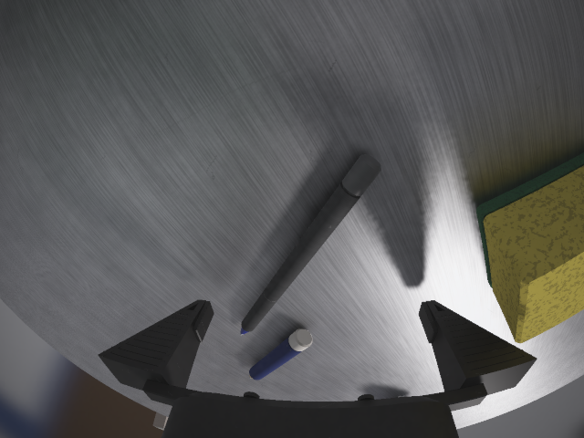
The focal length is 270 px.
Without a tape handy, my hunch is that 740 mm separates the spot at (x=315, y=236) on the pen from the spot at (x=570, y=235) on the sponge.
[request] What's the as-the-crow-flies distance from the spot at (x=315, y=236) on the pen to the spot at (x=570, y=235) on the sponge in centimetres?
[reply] 8.9 cm
